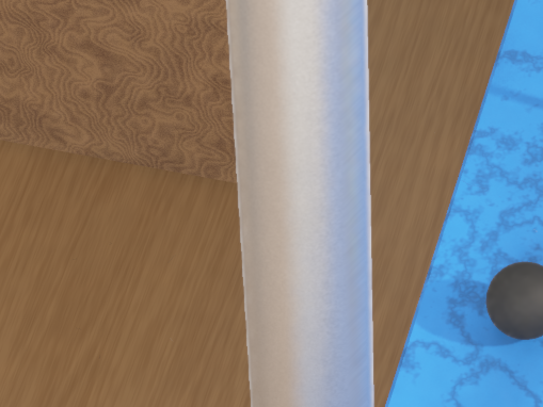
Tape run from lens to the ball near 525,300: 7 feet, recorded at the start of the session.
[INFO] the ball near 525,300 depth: 7 feet
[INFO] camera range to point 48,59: 11 feet
